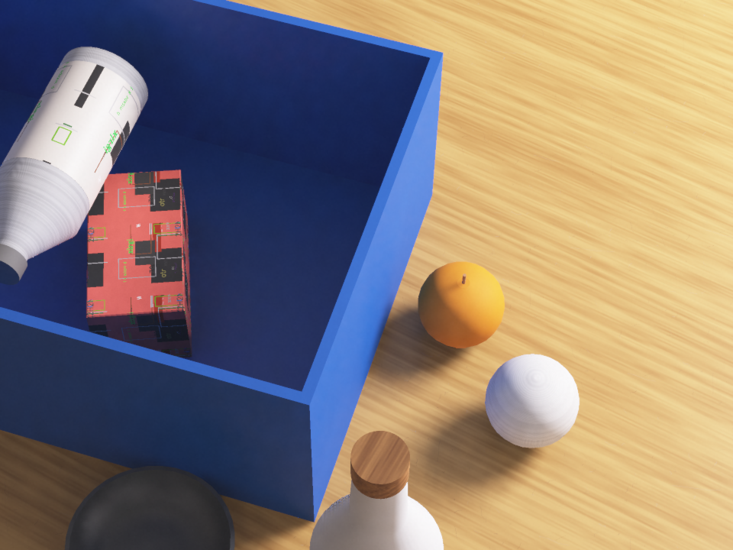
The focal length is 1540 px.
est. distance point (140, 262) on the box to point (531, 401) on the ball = 299 millimetres
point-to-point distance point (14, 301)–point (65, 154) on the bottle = 148 millimetres
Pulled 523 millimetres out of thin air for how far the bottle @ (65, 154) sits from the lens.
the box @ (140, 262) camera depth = 1120 millimetres
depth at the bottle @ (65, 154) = 1092 millimetres
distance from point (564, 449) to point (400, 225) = 201 millimetres
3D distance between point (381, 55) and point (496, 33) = 255 millimetres
